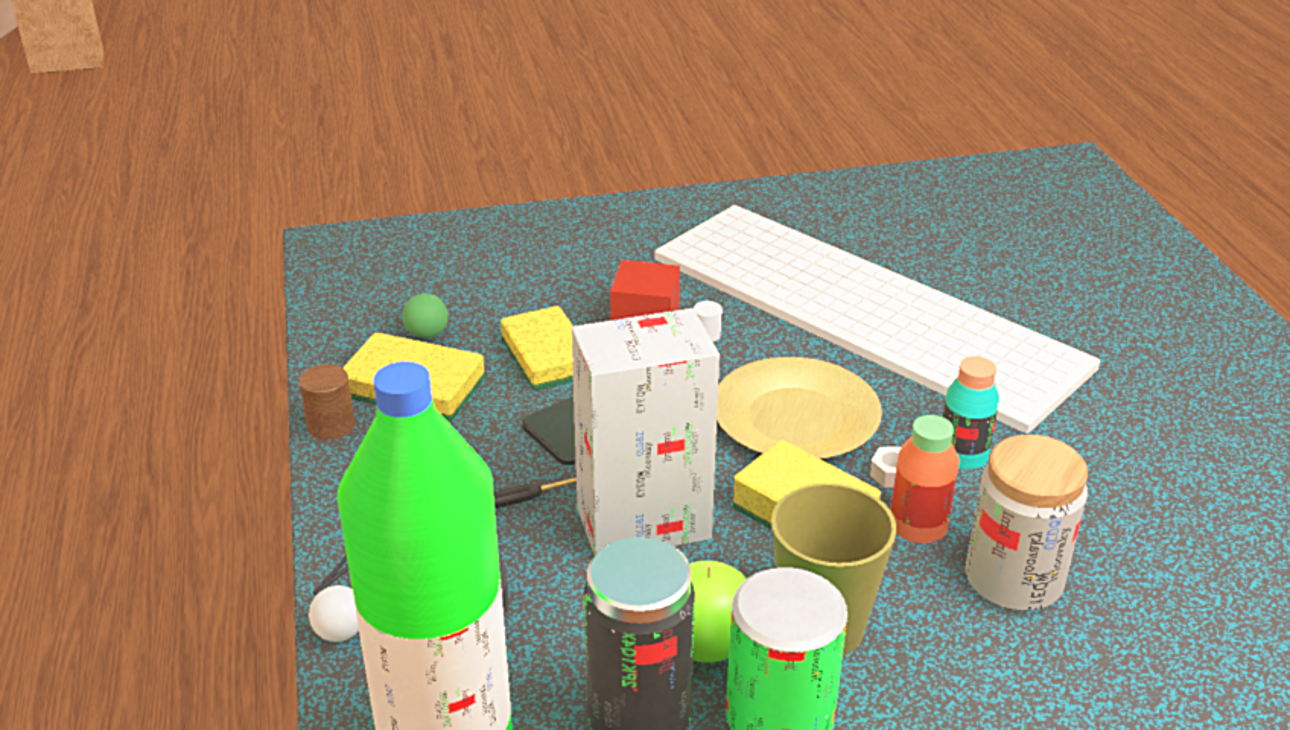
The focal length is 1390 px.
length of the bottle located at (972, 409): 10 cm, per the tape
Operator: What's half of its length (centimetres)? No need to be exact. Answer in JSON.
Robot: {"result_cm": 5}
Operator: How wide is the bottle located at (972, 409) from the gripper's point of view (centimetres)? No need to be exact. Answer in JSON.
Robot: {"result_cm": 4}
